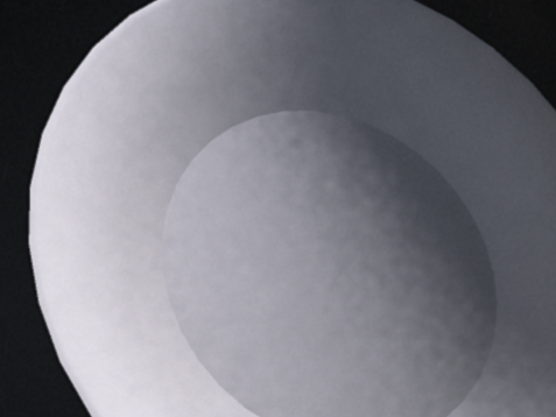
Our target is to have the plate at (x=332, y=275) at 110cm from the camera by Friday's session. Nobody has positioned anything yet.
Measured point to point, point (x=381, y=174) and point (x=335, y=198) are 2.2cm apart.
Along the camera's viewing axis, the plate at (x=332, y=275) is 44.2cm out.
